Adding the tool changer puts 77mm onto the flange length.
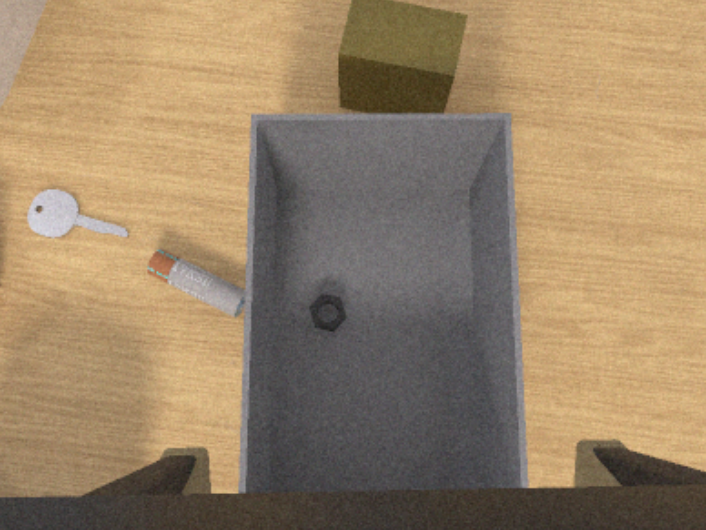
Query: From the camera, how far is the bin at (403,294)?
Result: Approx. 327mm
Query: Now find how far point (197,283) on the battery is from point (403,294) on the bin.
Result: Approx. 101mm
